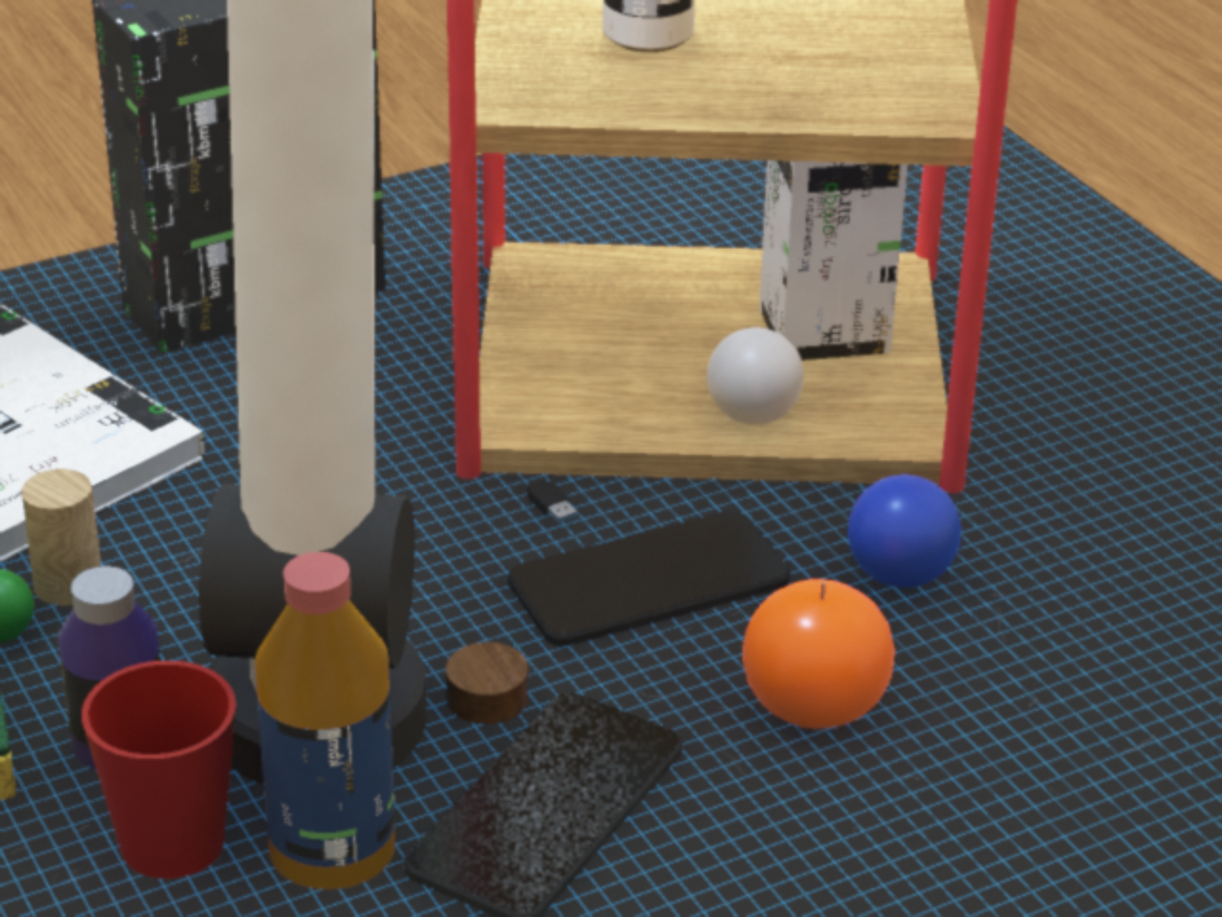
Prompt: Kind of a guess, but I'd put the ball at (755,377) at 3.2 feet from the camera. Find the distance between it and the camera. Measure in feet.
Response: 5.2

